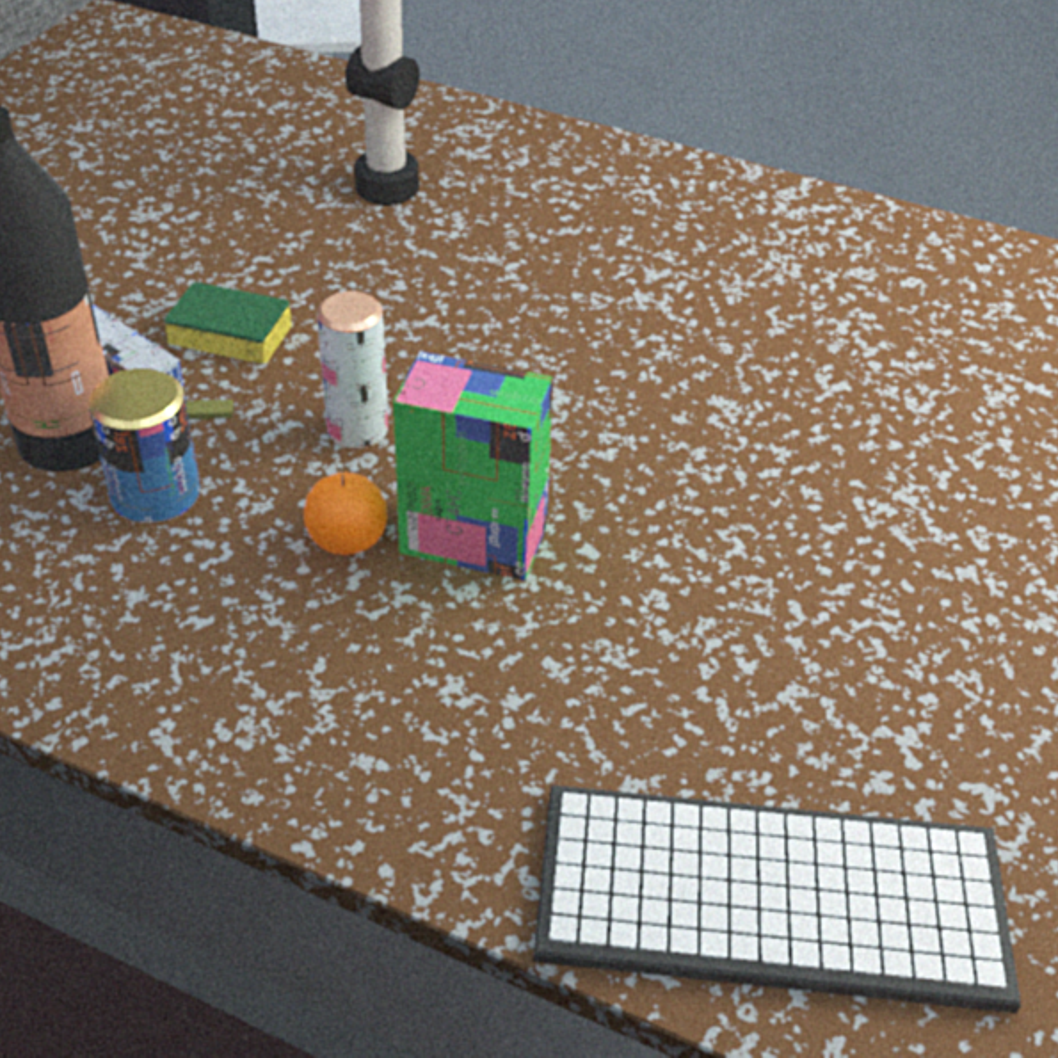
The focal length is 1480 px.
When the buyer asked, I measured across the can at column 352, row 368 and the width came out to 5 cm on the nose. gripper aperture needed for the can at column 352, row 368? 5 cm wide.
